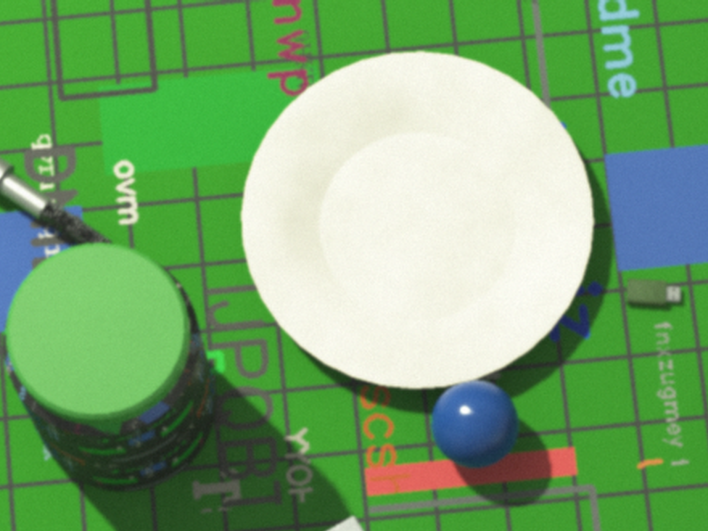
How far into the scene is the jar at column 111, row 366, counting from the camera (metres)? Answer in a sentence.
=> The jar at column 111, row 366 sits 1.43 m from the camera.
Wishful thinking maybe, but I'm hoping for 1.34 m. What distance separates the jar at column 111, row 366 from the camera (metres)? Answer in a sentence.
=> The z-distance from the camera to the jar at column 111, row 366 is 1.43 m.
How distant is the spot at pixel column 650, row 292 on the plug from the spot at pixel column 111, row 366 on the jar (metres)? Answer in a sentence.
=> The vector from the spot at pixel column 111, row 366 on the jar to the spot at pixel column 650, row 292 on the plug has a length of 0.3 m.
